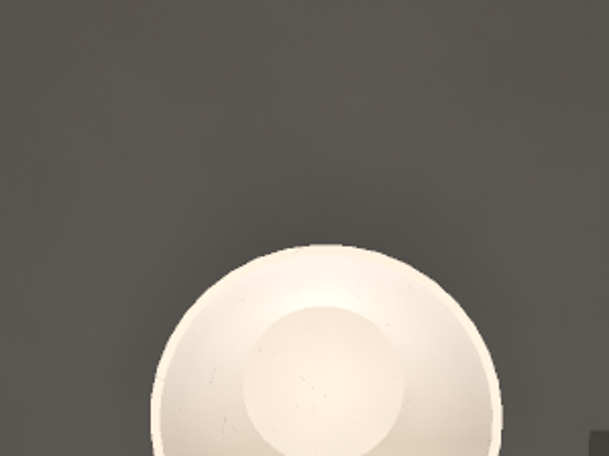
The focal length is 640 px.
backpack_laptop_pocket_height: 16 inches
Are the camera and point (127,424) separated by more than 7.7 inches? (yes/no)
Yes
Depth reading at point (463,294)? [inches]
~9.4 inches
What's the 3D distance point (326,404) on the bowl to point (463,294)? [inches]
~2.5 inches
